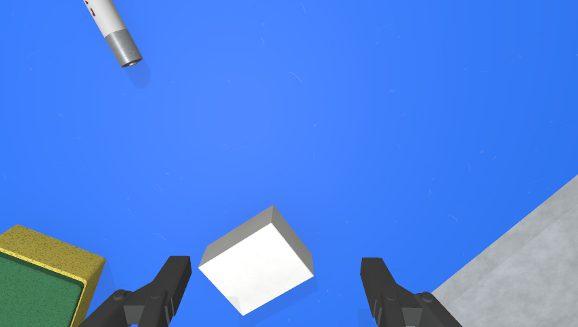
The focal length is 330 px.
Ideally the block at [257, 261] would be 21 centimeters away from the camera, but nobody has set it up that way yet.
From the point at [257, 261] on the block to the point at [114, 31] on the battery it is 17.1 centimeters.
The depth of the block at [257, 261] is 23.1 centimeters.
